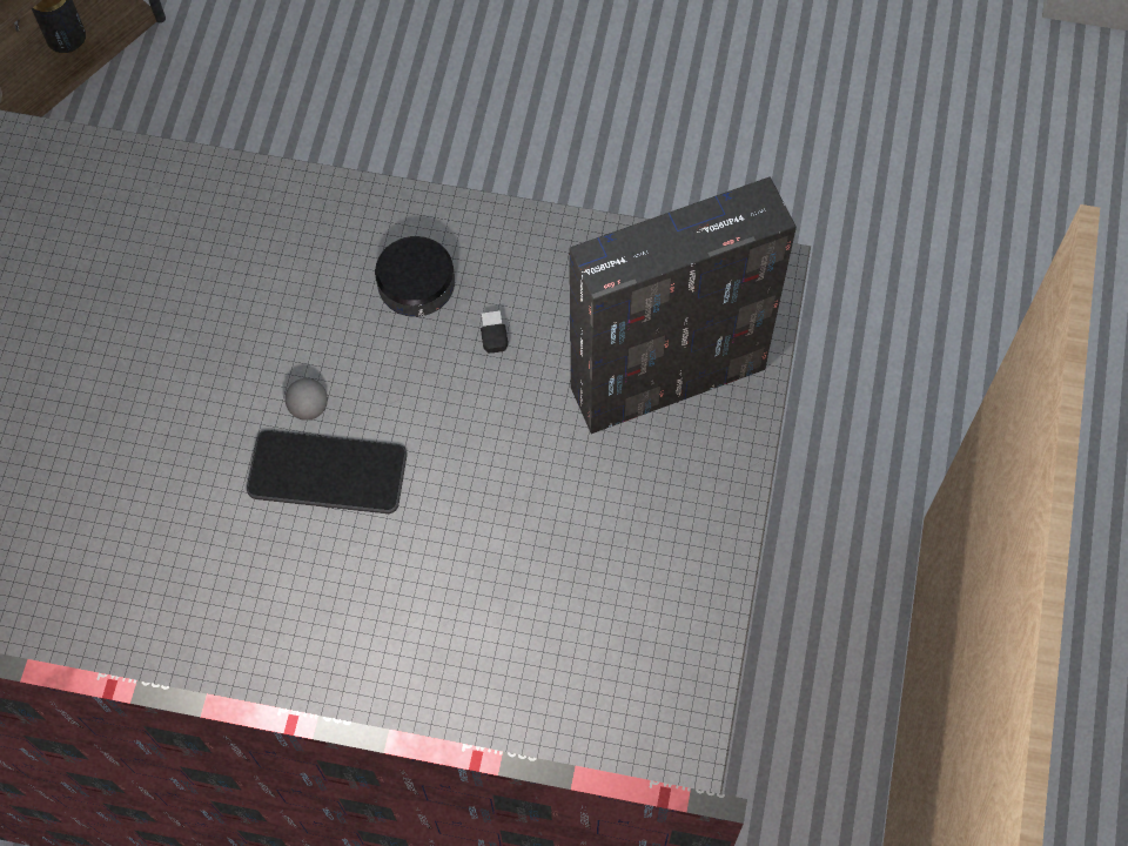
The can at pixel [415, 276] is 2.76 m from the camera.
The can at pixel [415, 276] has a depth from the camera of 2.76 m.
